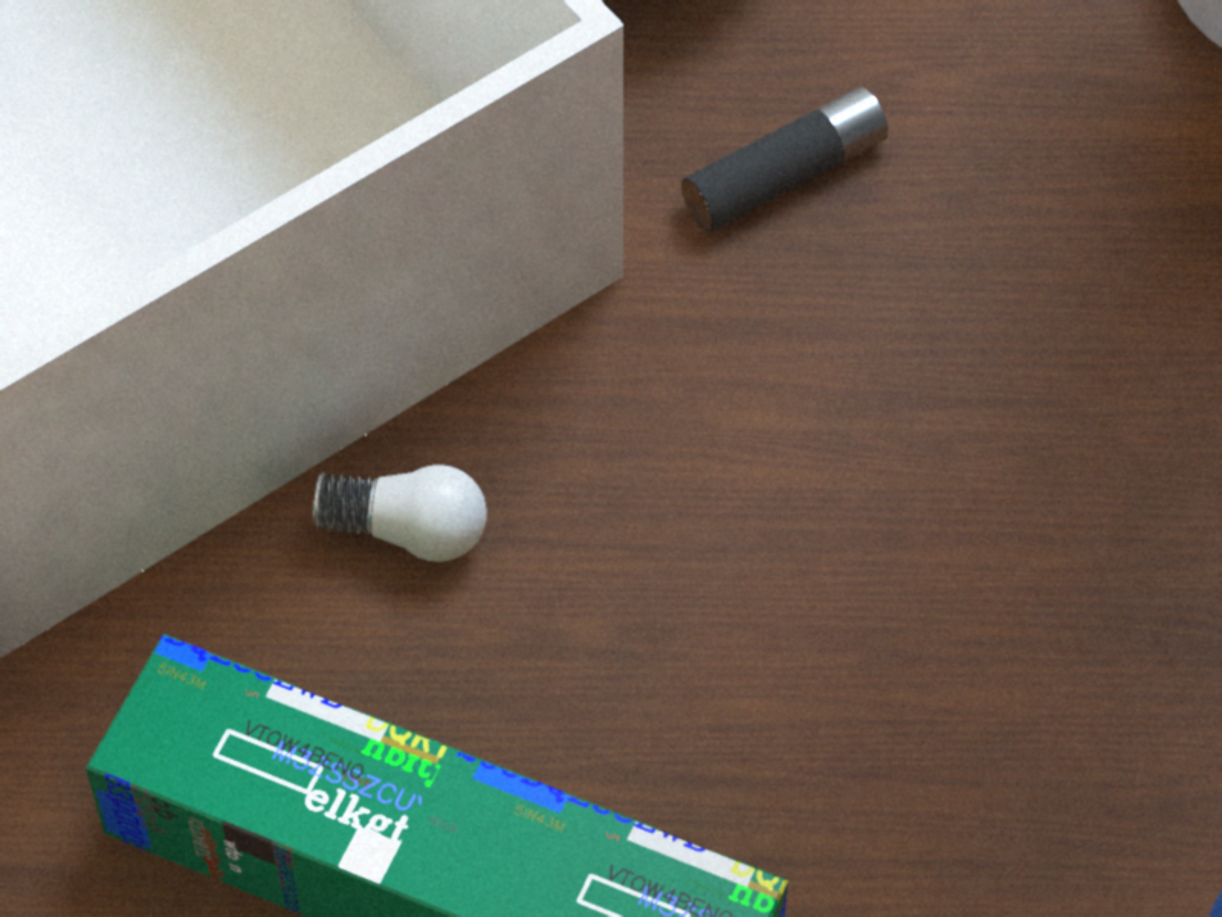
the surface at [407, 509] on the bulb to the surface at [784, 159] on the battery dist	17 cm
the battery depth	109 cm
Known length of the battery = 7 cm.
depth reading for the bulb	105 cm
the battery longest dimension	7 cm
